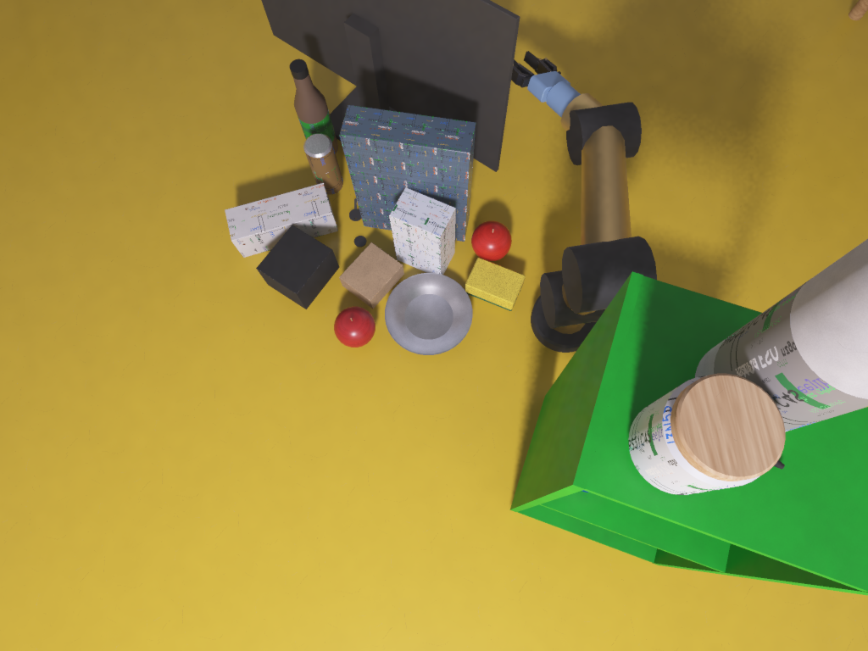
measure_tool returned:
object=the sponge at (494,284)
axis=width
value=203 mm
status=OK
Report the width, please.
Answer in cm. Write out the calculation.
Actual size = 20.3 cm (as stated)
No estimate is needed, so the answer is 20.3 cm.
